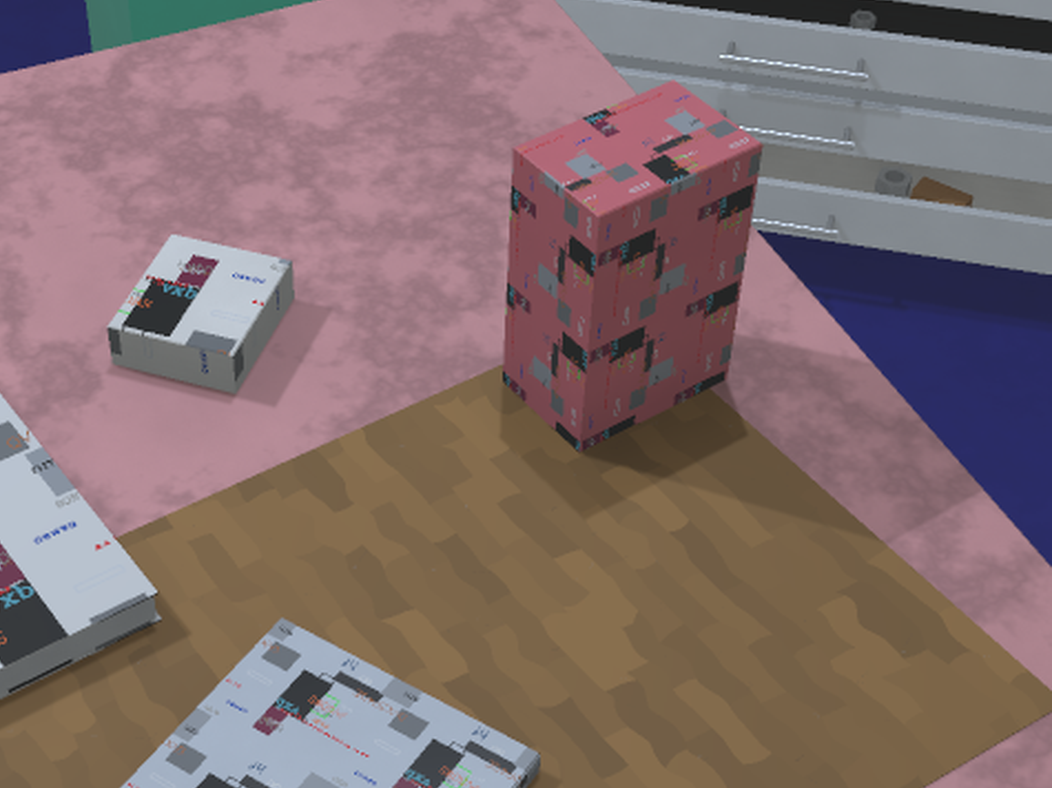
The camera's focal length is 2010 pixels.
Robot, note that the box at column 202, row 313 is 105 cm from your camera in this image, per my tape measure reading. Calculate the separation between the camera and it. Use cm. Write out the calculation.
Distance = 105.0 cm, as given
No estimate is needed, so the answer is 105.0 cm.
